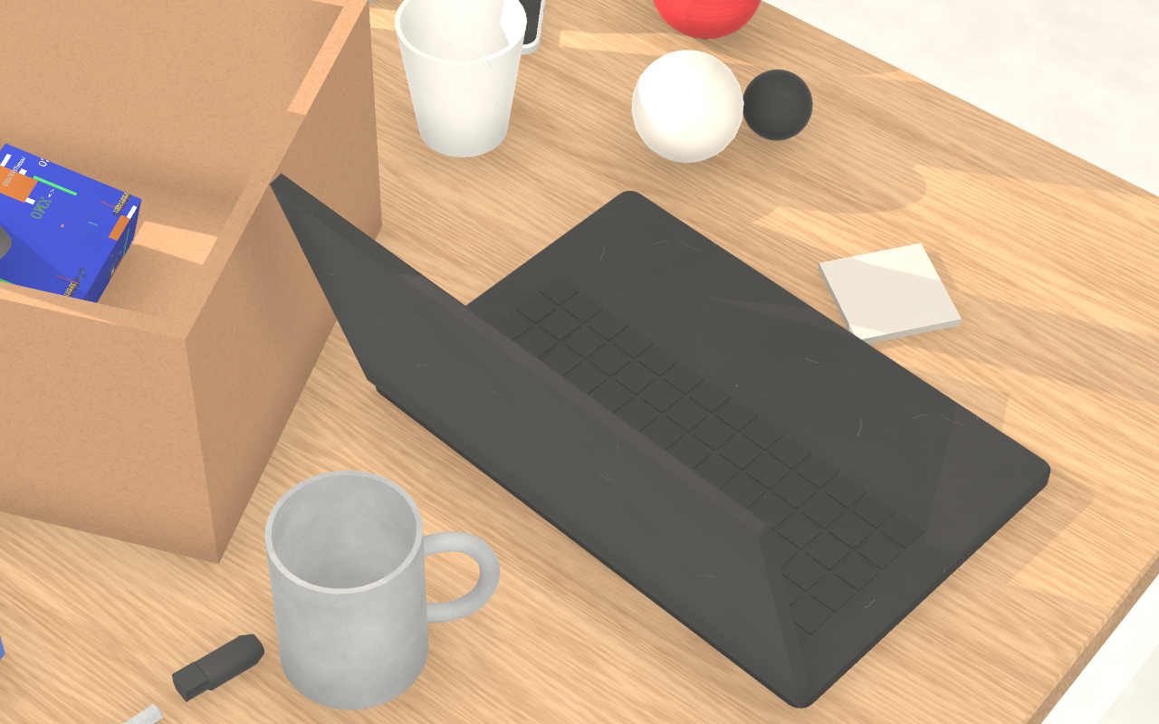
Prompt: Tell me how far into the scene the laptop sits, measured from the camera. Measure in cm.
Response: Approximately 132 cm.

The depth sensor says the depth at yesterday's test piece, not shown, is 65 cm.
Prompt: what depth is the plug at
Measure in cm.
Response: Approximately 120 cm.

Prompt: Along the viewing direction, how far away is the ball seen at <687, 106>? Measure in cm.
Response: Approximately 142 cm.

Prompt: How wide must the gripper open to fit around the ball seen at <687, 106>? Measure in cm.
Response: Approximately 7 cm.

